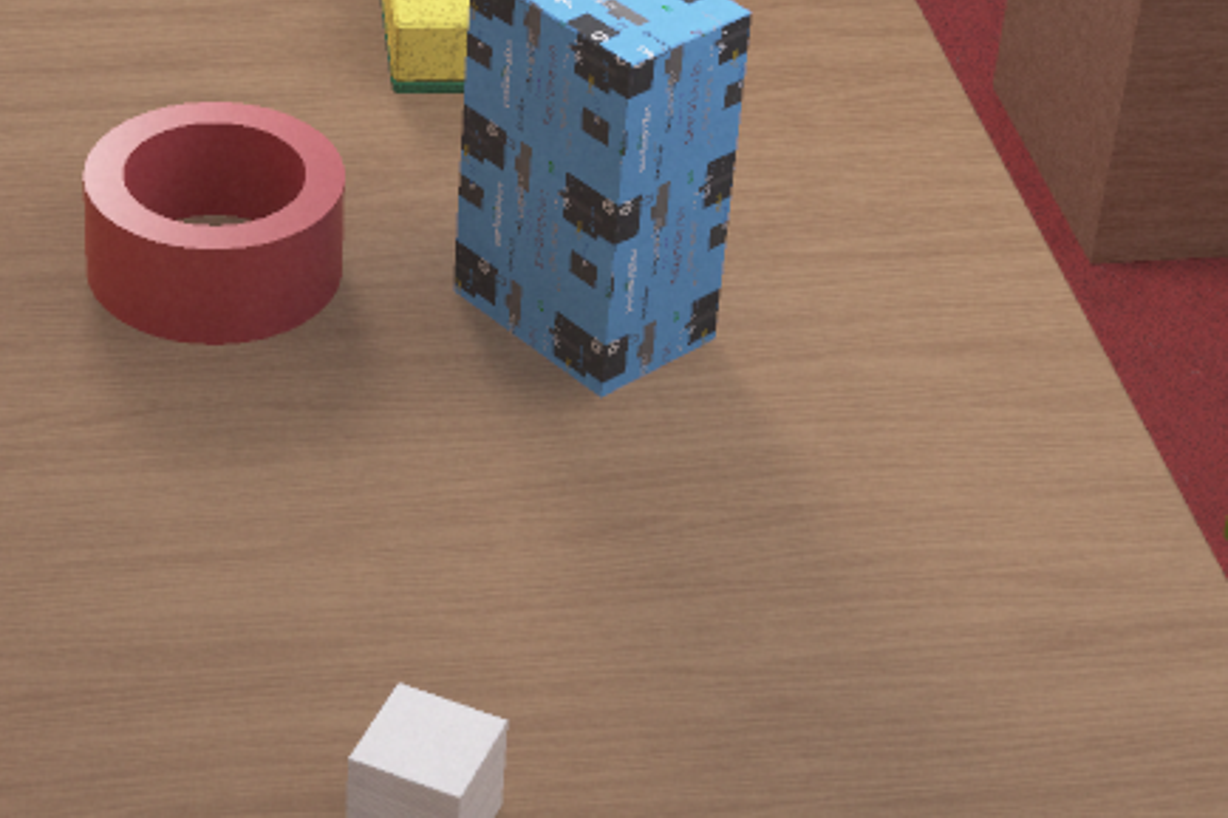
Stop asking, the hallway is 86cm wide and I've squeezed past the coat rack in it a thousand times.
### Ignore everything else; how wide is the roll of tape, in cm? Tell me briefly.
Looks like 10.4cm.

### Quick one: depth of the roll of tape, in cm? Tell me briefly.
Somewhere near 124.3cm.

